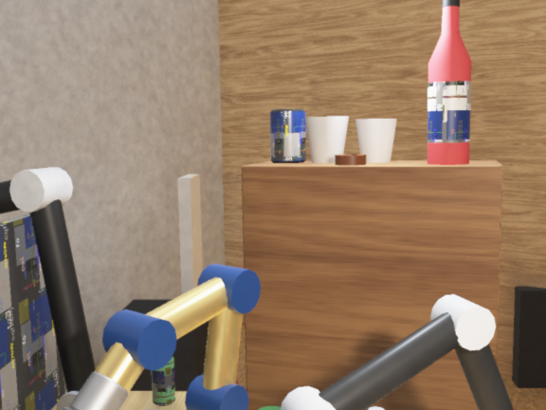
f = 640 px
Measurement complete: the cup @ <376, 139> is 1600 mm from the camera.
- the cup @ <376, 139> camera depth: 1600 mm
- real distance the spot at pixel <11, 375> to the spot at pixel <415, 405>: 999 mm
